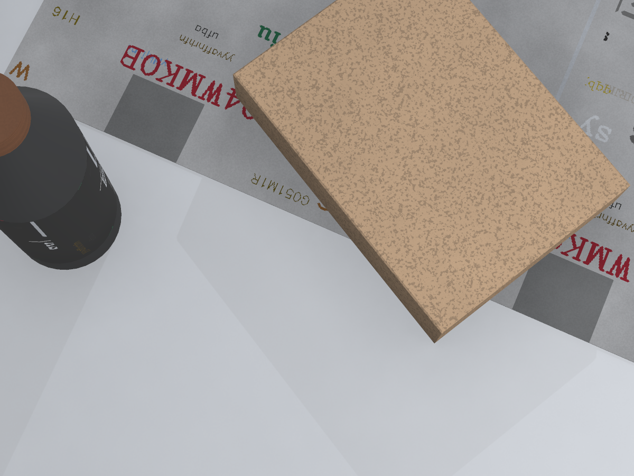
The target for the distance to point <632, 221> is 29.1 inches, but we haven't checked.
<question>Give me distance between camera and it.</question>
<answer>22.8 inches</answer>
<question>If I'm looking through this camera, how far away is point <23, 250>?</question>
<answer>21.6 inches</answer>
